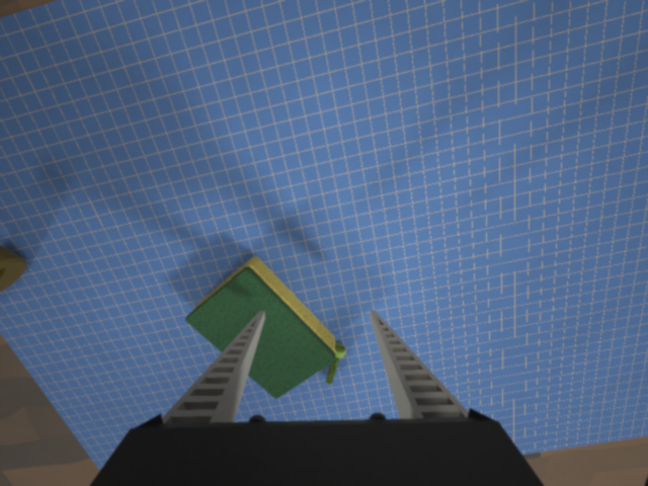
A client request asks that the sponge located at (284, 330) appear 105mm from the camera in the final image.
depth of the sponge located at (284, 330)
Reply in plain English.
The sponge located at (284, 330) sits about 171mm away.

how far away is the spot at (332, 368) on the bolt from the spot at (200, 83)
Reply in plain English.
219mm or so.

